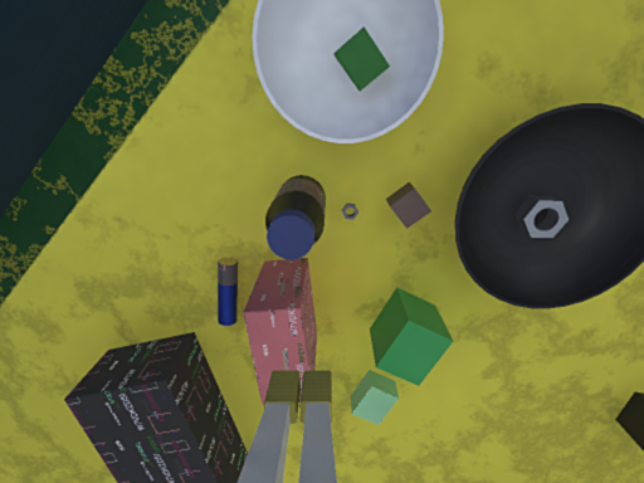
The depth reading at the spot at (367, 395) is 37 cm.
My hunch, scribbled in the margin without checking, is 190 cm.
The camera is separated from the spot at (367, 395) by 37 cm.
